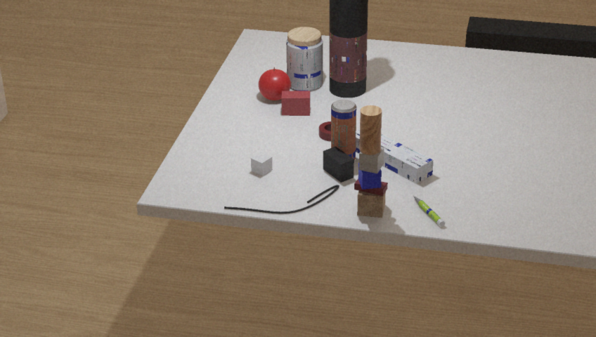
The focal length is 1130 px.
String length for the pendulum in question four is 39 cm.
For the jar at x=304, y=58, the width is 8 cm.
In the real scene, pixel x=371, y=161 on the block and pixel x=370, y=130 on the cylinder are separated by 7 cm, point to point.
